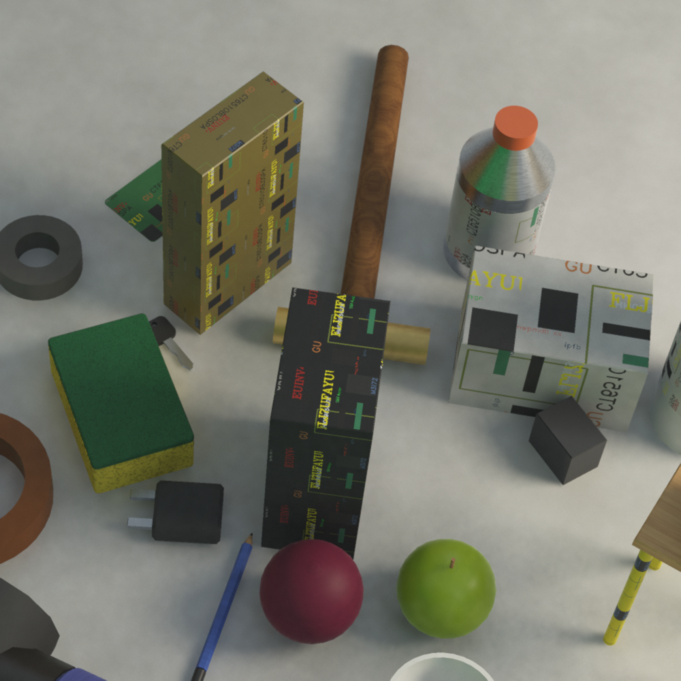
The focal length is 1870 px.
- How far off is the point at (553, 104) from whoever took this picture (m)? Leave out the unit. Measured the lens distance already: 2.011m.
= 2.011
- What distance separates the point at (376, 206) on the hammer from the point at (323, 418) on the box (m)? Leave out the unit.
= 0.417
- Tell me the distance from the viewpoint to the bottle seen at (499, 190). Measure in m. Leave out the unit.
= 1.752
